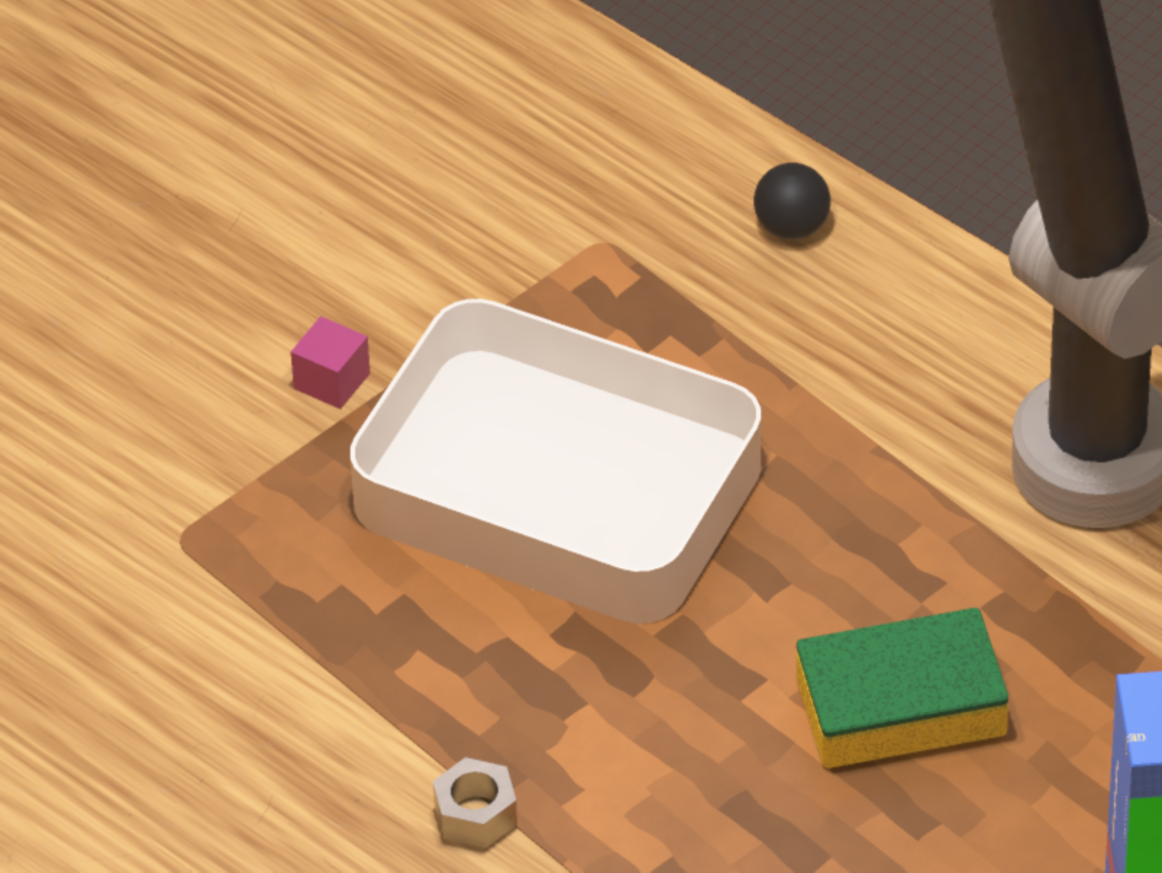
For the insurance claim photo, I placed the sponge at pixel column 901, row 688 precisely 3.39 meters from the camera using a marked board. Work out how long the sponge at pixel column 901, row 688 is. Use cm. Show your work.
Distance from the camera ≈ 339.0 cm (as stated)
Opposite edges: (804, 705), (998, 669)
Size in the image = √((998 − 804)² + (705 − 669)²) = 197 px
Focal length ≈ 6600 px
Physical size = distance from the camera × size in the image ÷ focal length = 339.0 × 197 ÷ 6600 = 10.1 cm
